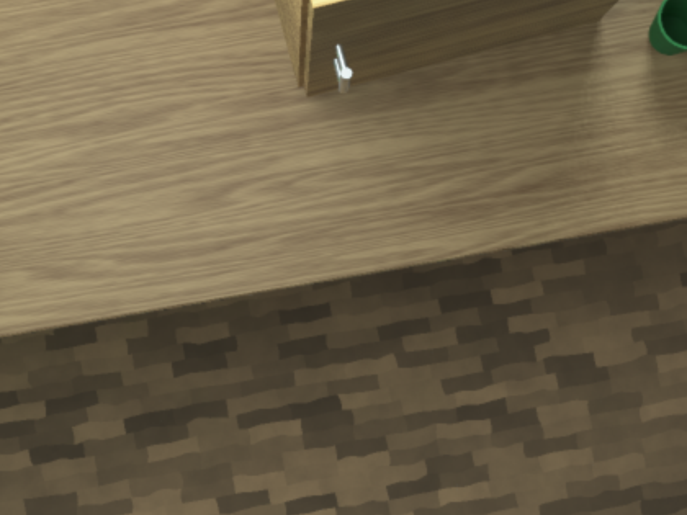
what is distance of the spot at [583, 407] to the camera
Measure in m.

Depth: 2.74 m.

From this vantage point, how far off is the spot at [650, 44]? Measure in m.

Estimated at 2.14 m.

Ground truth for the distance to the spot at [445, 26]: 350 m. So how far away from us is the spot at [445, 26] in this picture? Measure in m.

Roughly 1.86 m. The 350 m figure must have the wrong number or unit.

